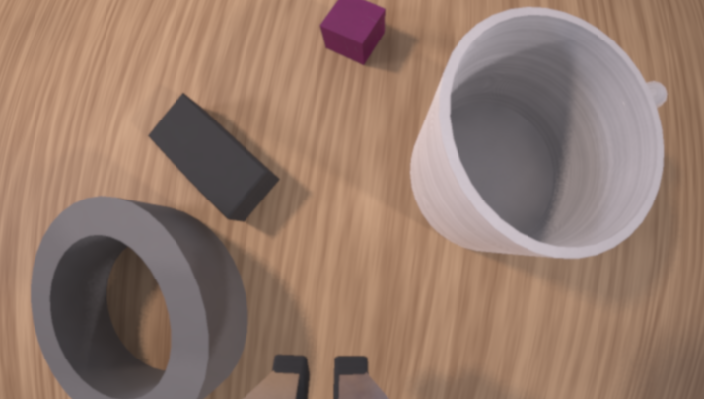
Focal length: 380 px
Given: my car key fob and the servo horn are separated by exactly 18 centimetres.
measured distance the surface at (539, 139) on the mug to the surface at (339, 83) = 10.9 centimetres
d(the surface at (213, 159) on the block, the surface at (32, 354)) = 21.3 centimetres
